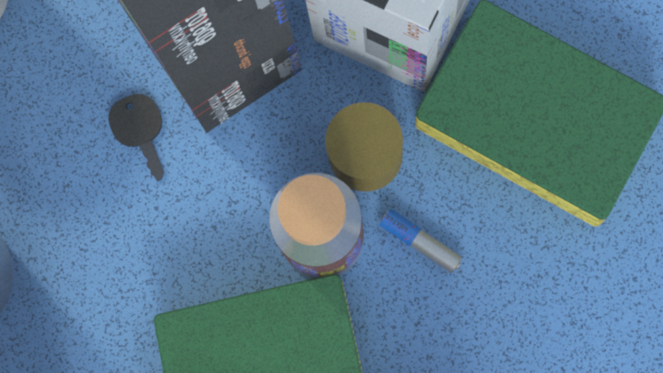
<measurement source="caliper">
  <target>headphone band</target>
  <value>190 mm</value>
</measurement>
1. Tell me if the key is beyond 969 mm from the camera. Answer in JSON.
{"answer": false}
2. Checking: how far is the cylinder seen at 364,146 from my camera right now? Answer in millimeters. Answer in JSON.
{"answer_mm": 763}
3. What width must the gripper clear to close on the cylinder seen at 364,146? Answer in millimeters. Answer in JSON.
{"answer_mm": 37}
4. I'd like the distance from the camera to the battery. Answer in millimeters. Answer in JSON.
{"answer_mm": 783}
